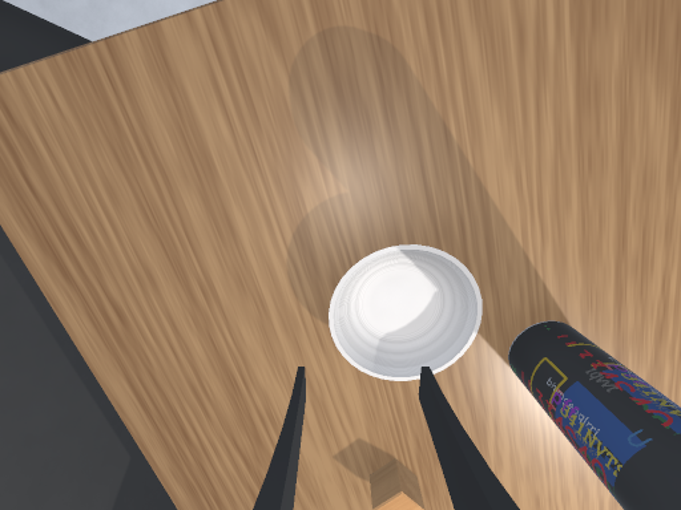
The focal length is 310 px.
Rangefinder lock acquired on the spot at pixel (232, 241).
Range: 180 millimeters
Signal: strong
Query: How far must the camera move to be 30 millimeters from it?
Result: 150 millimeters
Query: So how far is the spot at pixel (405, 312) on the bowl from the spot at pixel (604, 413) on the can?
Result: 100 millimeters
